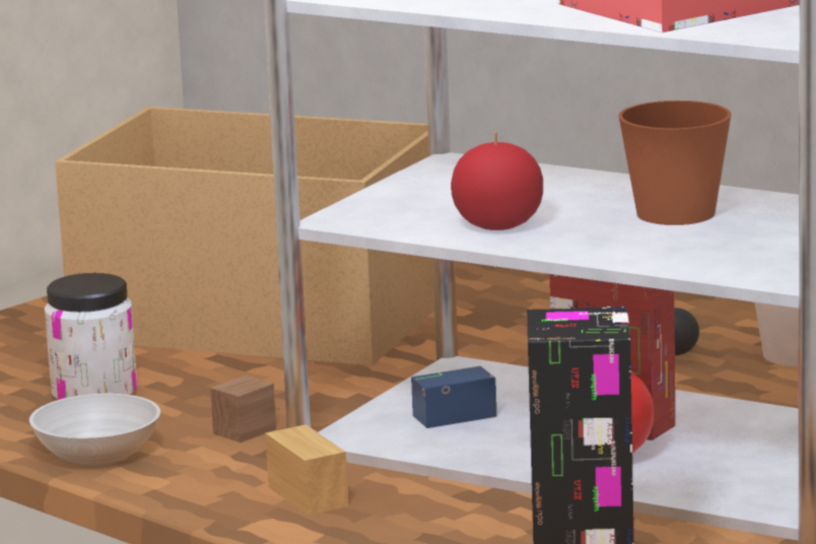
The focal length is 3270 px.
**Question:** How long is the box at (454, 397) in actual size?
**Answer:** Around 7 centimeters

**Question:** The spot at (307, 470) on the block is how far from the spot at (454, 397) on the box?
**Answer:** Around 21 centimeters

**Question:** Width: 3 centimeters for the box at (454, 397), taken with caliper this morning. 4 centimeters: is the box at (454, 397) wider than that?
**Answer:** No

